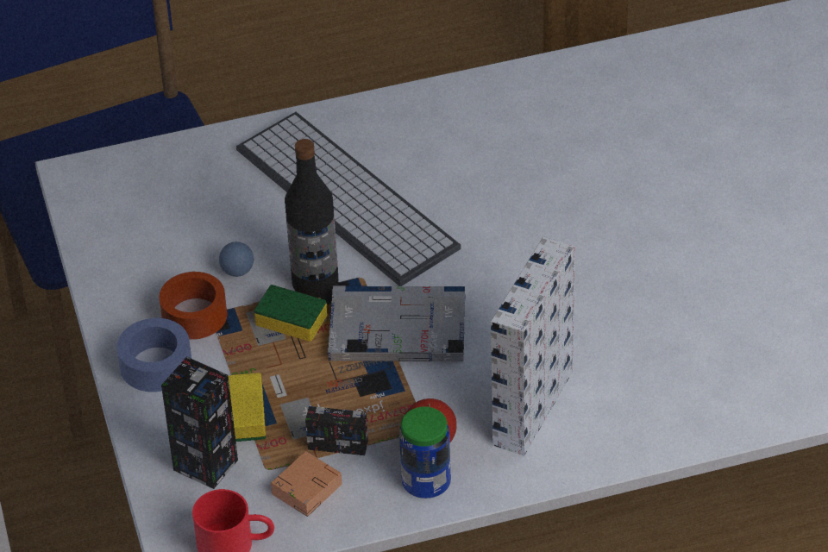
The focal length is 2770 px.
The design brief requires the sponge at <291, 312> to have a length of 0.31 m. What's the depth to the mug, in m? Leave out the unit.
4.14
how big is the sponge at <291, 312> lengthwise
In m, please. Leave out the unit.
0.11
